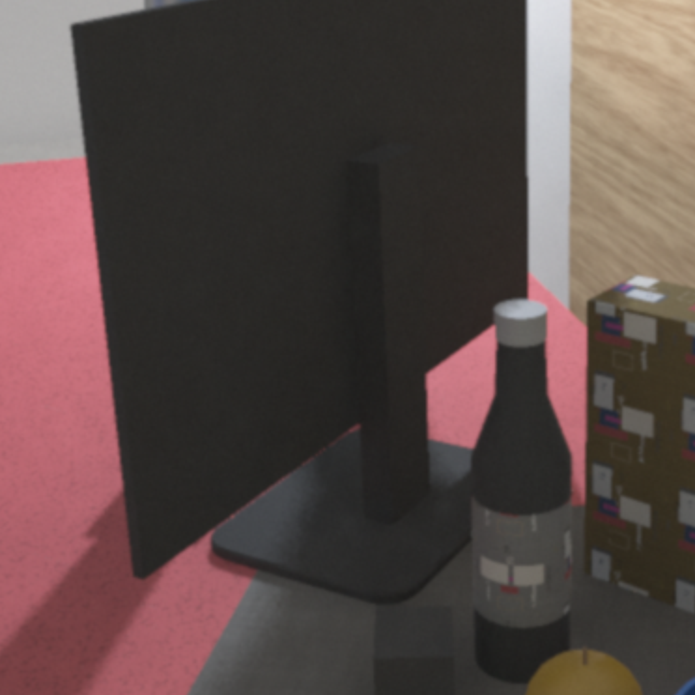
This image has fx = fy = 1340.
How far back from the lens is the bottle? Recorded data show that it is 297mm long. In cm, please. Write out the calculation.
Physical size ≈ 29.7 cm, as given
Endpoints: (521, 299), (521, 682)
Apparent size = 682 − 299 = 383 px
Distance from the camera = focal length × physical size / apparent size = 1340 × 29.7 / 383 = 103.9 cm
